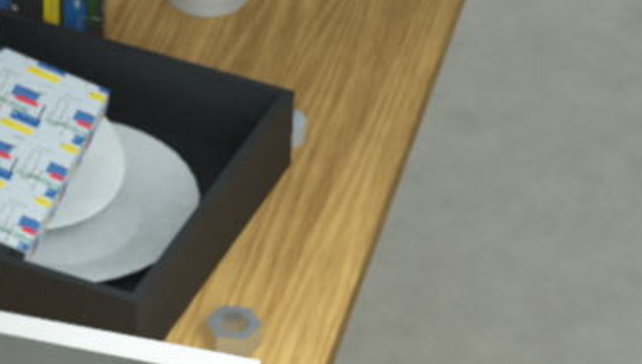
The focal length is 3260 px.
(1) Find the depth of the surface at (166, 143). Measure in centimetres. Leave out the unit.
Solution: 271
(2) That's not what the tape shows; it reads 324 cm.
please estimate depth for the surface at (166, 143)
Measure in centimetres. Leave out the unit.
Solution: 324
